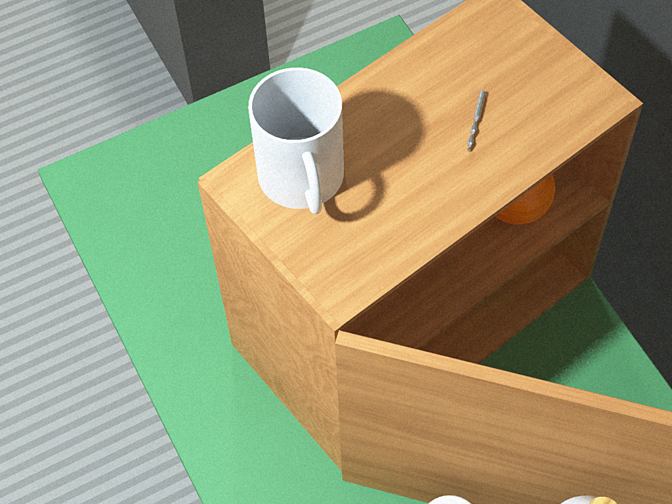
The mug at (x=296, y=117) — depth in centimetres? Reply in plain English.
The distance between the lens and the mug at (x=296, y=117) is 126.5 centimeters.

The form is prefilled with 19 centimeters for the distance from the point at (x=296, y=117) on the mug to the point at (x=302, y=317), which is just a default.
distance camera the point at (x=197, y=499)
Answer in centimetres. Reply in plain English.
Along the camera's viewing axis, the point at (x=197, y=499) is 226.2 centimeters out.

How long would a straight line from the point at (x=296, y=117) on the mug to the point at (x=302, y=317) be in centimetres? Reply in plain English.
Measured point to point, the point at (x=296, y=117) on the mug and the point at (x=302, y=317) are 19.7 centimeters apart.

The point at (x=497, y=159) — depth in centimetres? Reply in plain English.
The camera is separated from the point at (x=497, y=159) by 127.8 centimeters.

